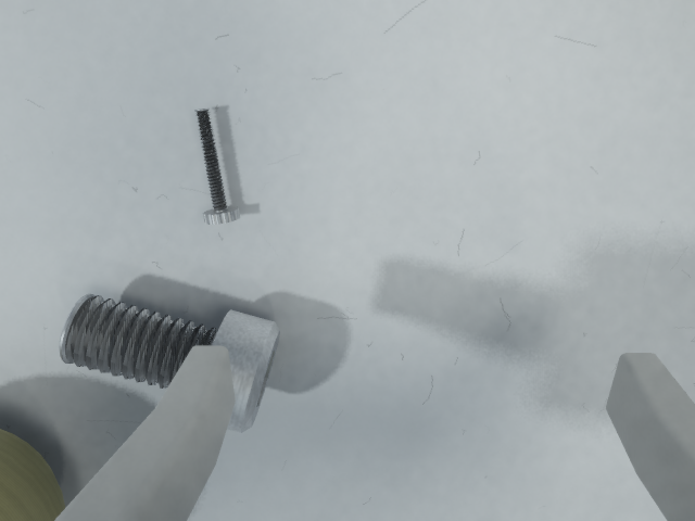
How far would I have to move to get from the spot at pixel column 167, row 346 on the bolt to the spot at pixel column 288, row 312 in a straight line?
0.035 meters
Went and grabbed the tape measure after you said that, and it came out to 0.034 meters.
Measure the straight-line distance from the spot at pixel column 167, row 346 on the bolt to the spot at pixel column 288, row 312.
0.034 meters
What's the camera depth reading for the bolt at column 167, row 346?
0.151 meters
